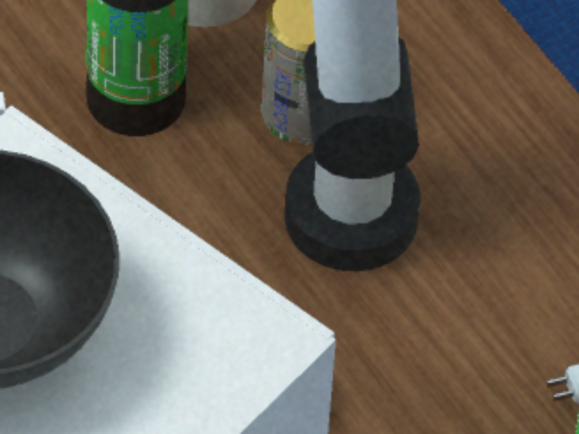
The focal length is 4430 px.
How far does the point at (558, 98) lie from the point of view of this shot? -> 3.4 meters
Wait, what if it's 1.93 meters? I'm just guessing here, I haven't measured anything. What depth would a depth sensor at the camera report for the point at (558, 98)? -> 3.4 meters
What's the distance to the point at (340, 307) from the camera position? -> 3.28 meters
